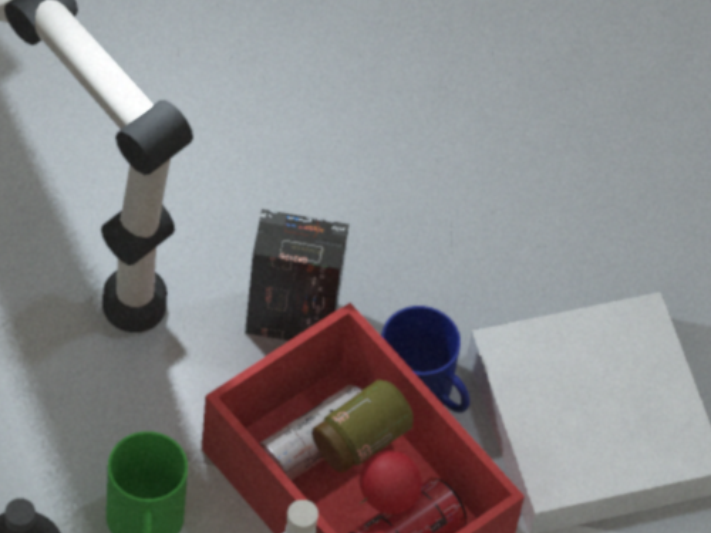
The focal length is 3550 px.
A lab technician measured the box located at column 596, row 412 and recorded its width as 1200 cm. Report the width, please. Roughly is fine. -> About 23 cm, going by the photo. Is 1200 cm a typo?
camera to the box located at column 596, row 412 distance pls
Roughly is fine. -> 393 cm
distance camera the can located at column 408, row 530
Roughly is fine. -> 382 cm
